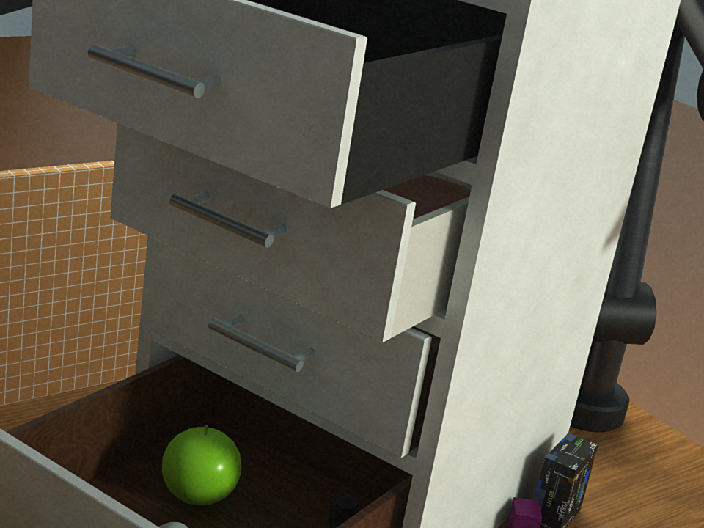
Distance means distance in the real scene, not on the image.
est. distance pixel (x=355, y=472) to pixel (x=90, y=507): 0.34 m
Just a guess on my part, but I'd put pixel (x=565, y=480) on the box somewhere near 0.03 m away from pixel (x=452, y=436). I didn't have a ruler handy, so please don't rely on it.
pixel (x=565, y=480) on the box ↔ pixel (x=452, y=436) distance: 0.22 m
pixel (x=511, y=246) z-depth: 1.03 m
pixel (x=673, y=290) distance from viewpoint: 4.07 m
